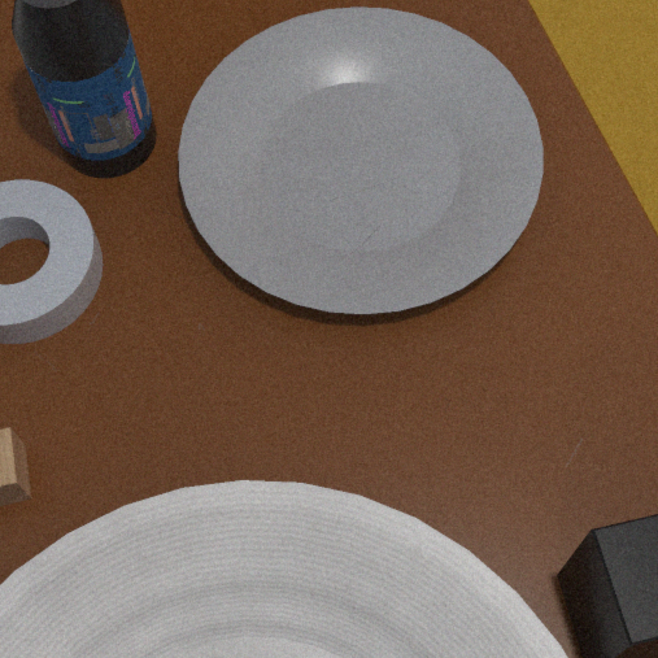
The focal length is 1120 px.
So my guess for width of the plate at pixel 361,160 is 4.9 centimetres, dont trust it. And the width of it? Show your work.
Distance ≈ 48.2 cm
Opposite edges: (179, 160), (541, 160)
Apparent span = 541 − 179 = 362 px
Physical span = distance × apparent span / focal length = 48.2 × 362 / 1120 = 15.6 cm
